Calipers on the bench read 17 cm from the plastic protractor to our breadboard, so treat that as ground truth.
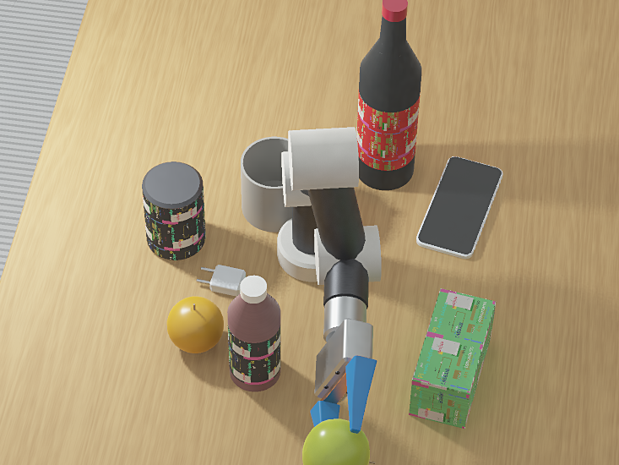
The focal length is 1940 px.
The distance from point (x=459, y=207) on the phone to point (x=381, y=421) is 33 cm.
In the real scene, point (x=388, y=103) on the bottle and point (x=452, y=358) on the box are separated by 33 cm, point to point.
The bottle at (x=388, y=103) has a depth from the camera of 235 cm.
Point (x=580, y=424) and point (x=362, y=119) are 46 cm apart.
